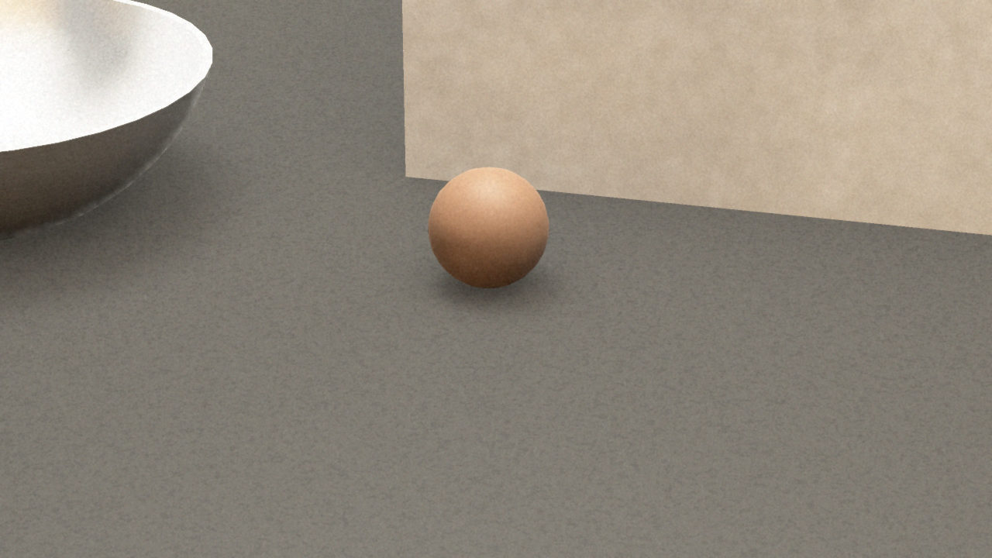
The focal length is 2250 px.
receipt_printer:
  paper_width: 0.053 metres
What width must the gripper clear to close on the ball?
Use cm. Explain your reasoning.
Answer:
Depth ≈ 67.2 cm
Opposite edges: (428, 227), (548, 227)
Apparent span = 548 − 428 = 120 px
Actual span = depth × apparent span ÷ focal length = 67.2 × 120 ÷ 2250 = 3.6 cm
